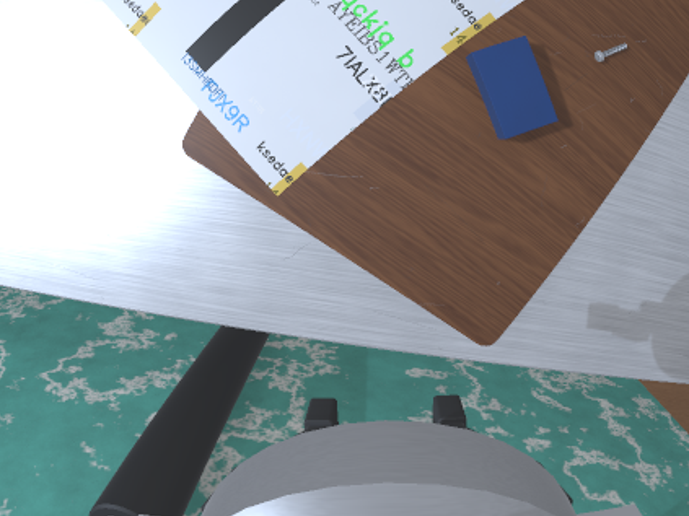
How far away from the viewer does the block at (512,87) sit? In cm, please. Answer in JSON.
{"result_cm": 25.7}

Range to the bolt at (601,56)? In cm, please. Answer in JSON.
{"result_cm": 25.6}

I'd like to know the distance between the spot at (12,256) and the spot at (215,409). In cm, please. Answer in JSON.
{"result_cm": 34.5}

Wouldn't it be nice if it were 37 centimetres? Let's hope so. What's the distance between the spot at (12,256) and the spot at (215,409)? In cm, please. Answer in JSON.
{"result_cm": 34.5}

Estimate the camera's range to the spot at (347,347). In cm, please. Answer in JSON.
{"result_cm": 94.2}

